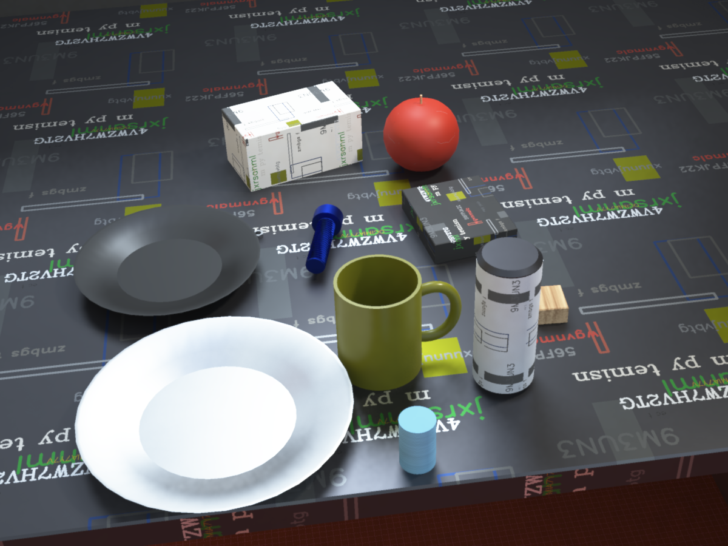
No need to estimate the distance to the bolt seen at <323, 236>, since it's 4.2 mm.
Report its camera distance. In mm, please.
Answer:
4.2 mm can't be right. It looks like about 1090 mm.
